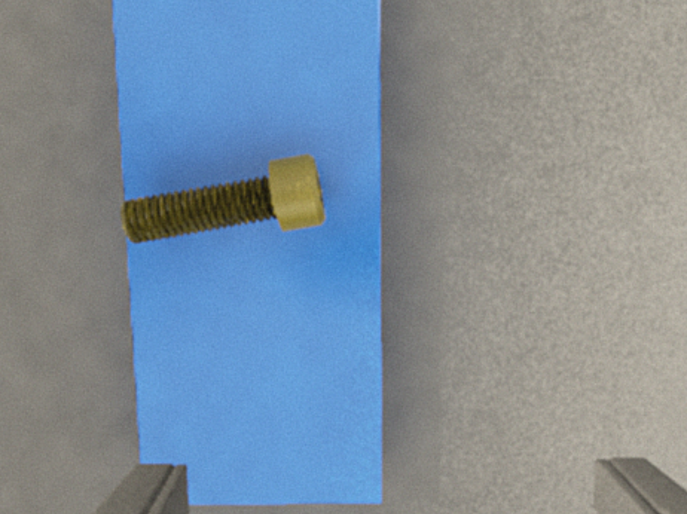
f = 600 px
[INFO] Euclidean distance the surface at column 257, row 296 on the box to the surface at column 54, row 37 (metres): 0.165
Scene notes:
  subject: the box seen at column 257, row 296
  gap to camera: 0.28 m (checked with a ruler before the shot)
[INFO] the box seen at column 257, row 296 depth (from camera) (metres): 0.28
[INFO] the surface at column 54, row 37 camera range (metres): 0.302
